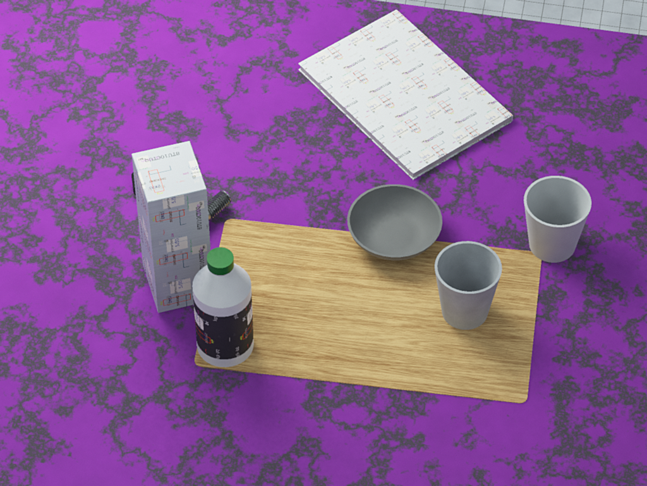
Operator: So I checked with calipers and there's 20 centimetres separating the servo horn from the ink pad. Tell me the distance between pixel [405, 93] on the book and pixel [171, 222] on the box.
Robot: ~46 centimetres
